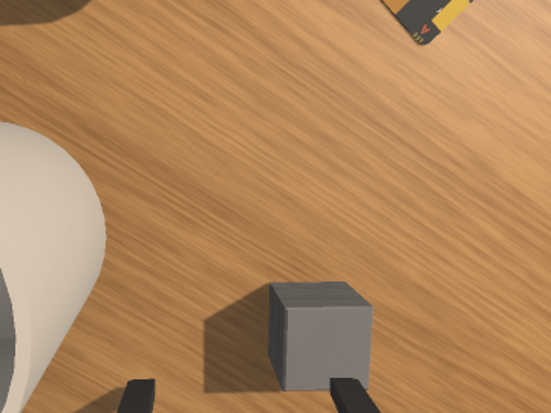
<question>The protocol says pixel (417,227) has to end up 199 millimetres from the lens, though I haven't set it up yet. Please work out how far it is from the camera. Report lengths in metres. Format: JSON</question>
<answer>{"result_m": 0.206}</answer>
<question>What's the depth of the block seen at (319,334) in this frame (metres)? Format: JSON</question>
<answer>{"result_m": 0.171}</answer>
